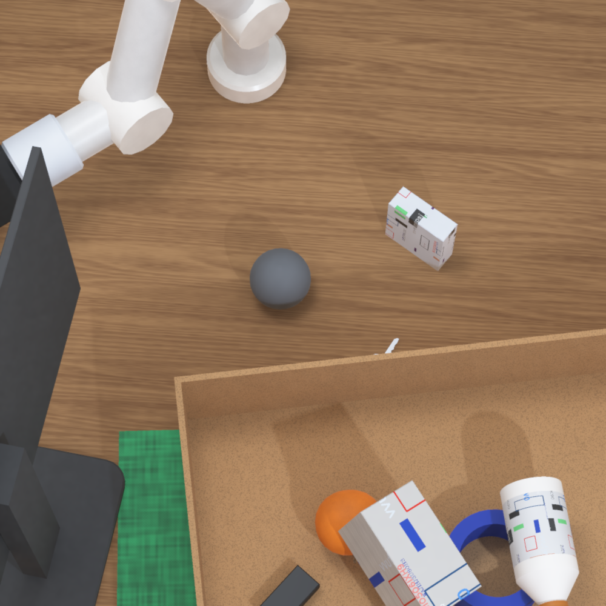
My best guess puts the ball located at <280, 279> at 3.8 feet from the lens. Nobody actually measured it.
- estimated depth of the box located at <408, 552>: 5.8 feet
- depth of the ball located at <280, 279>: 6.4 feet
